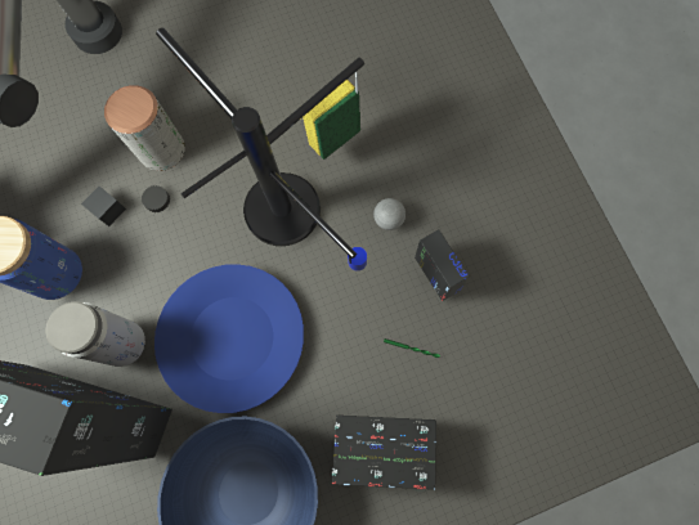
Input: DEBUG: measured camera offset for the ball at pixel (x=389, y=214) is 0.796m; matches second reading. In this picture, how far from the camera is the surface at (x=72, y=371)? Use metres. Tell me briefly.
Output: Depth: 0.798m.
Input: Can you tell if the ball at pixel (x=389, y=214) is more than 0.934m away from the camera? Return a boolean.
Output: false
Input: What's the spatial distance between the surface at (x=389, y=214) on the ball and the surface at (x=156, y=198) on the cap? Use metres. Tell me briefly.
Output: Straight line: 0.327m.
